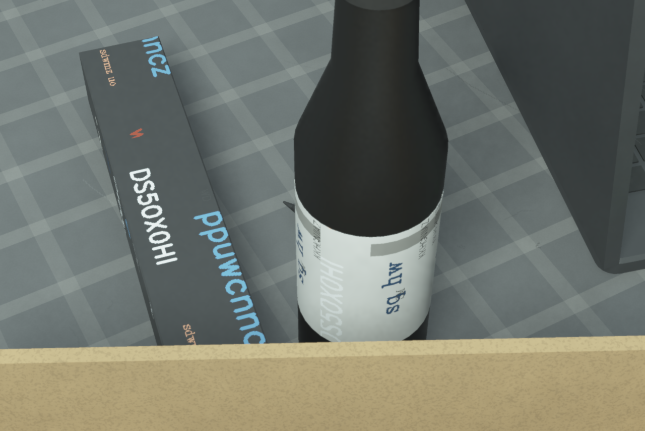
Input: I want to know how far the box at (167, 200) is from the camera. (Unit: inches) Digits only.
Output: 22.7
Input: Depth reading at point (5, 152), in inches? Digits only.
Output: 25.6
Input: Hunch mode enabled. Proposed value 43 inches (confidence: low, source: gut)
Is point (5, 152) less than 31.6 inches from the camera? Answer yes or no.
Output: Yes
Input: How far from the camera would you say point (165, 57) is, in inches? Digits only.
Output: 25.4
